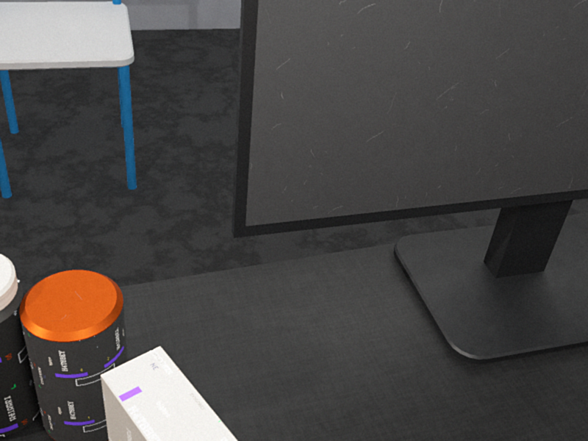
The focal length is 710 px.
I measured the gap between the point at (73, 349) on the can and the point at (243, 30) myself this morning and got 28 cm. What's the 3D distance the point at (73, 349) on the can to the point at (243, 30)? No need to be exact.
Straight line: 28 cm.
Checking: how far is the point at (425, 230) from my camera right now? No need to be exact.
Depth: 274 cm.
